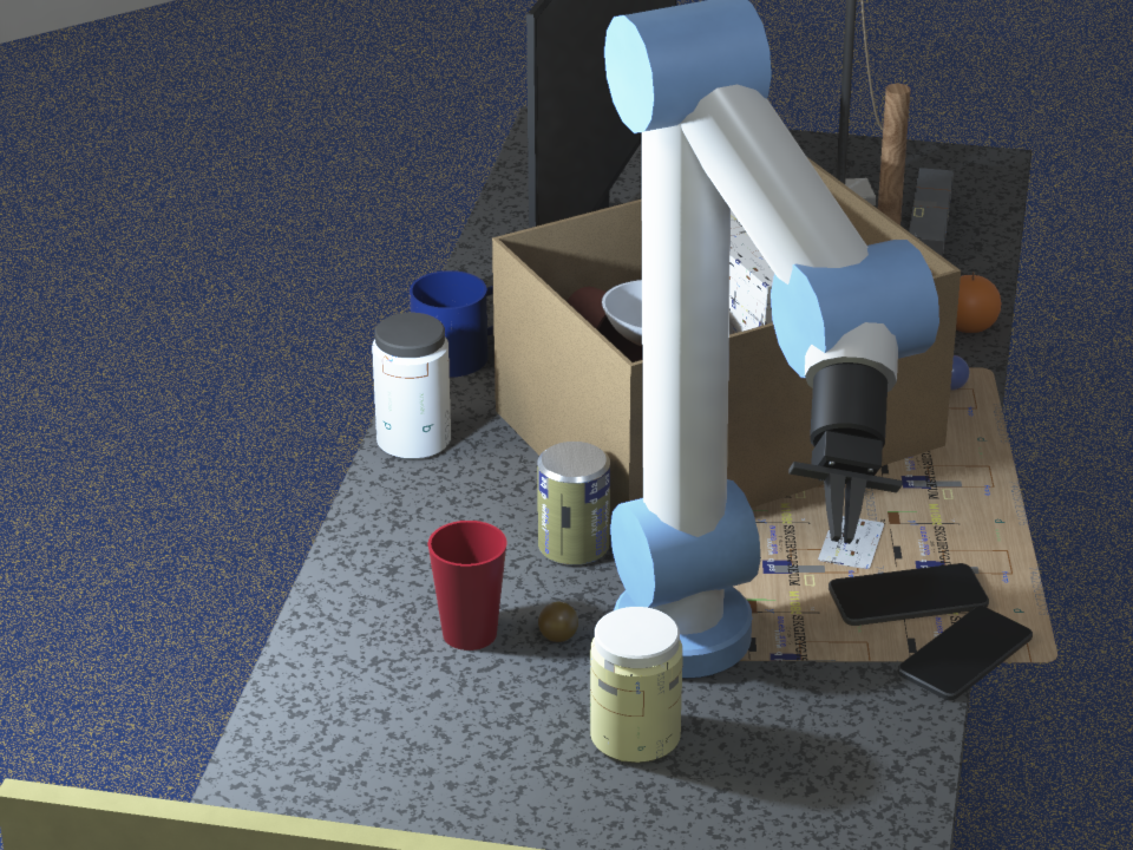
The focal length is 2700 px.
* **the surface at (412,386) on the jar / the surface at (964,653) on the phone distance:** 0.66m
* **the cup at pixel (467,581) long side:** 0.13m
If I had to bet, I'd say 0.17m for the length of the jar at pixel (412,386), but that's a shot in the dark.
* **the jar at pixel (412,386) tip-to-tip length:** 0.16m
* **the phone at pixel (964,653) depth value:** 2.63m
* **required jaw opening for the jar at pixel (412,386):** 0.08m
